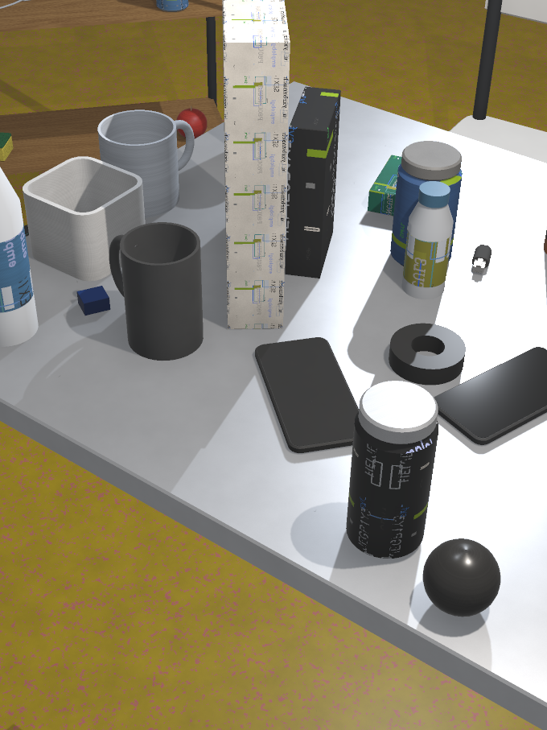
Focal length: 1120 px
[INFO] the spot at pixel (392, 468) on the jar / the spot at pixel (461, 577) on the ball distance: 4 inches
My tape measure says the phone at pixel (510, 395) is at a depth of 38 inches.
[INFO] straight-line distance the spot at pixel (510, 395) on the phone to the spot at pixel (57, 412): 15 inches
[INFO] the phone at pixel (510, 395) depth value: 38 inches
